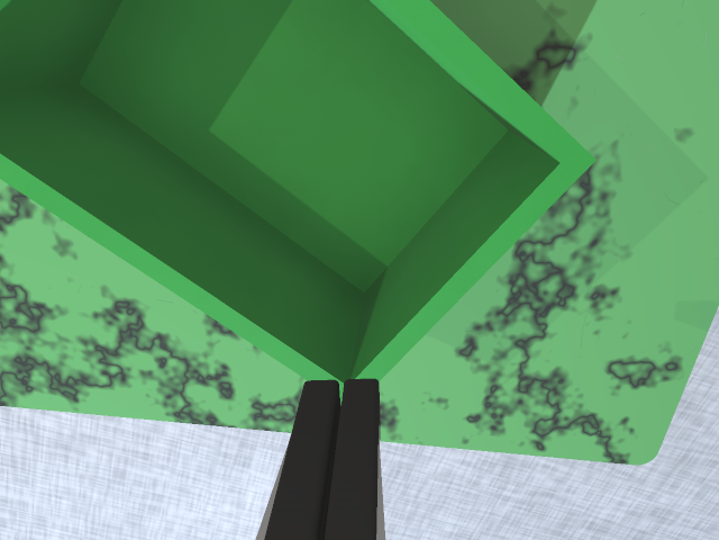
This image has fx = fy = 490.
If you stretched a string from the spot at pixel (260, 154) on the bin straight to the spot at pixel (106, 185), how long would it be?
74 millimetres
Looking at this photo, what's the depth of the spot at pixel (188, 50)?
225 millimetres
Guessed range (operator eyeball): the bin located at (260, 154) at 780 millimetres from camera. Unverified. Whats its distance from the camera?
240 millimetres
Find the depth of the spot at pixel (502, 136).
226 millimetres
